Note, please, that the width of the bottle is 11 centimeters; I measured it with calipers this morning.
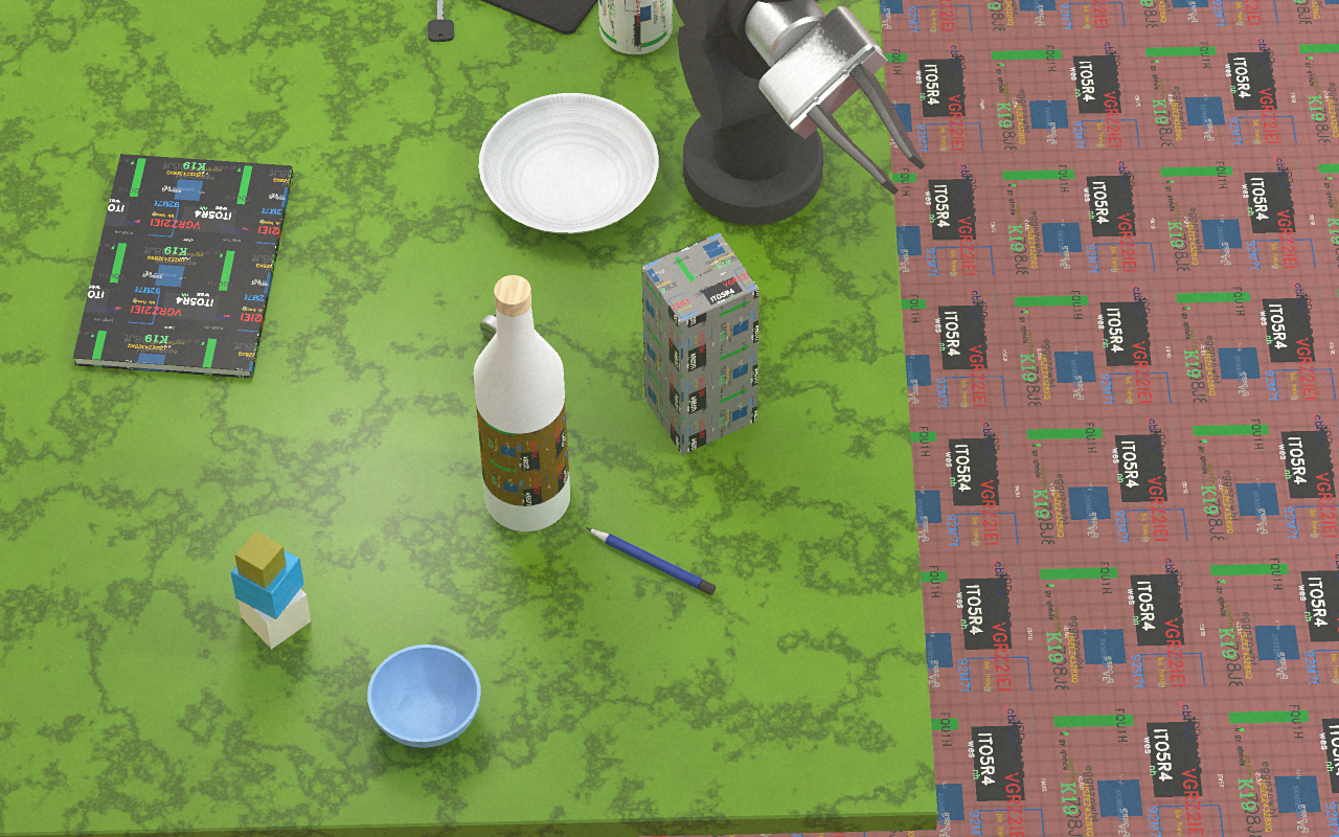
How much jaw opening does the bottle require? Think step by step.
True size ≈ 11.0 cm, as given
Answer: 11.0 cm
